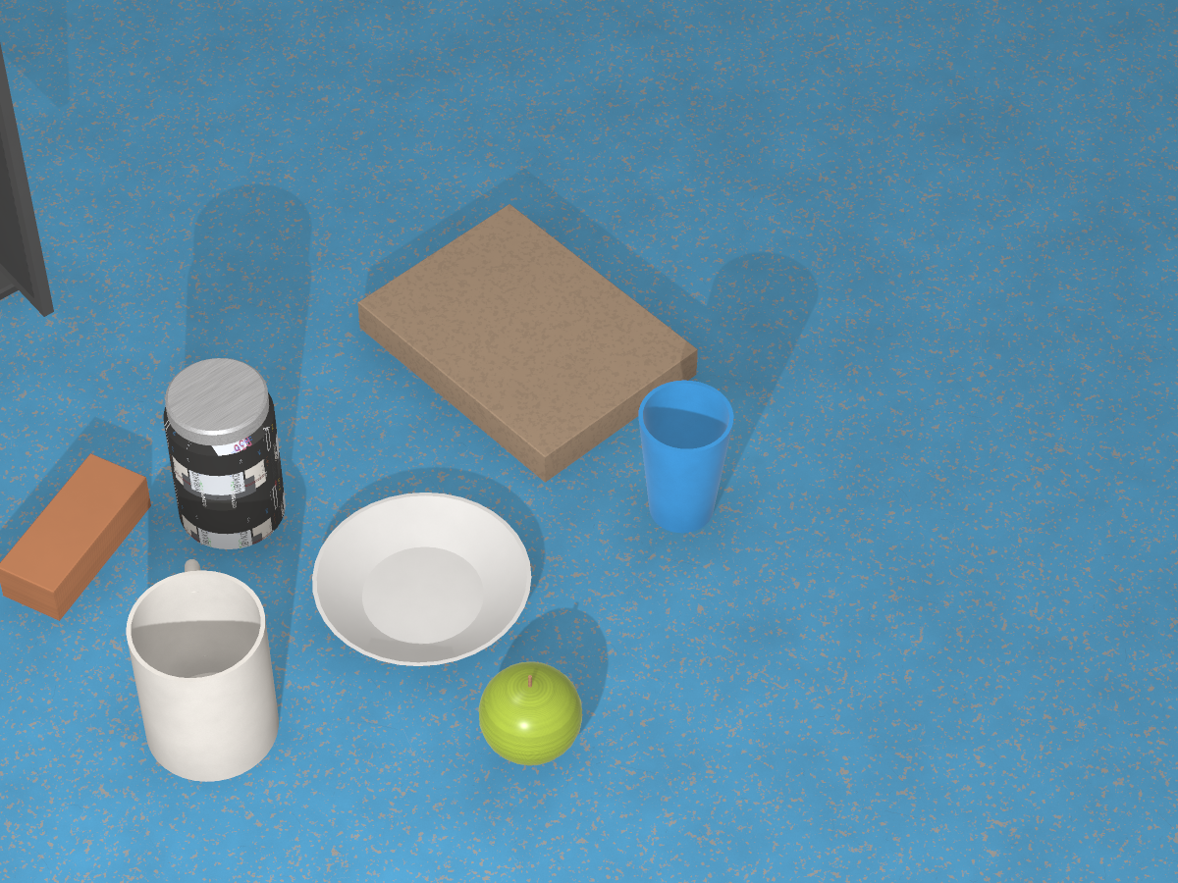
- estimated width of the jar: 7 cm.
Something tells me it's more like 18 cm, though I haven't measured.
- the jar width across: 7 cm.
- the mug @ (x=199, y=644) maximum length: 14 cm.
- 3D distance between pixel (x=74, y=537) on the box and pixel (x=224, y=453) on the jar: 13 cm.
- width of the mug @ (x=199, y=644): 9 cm.
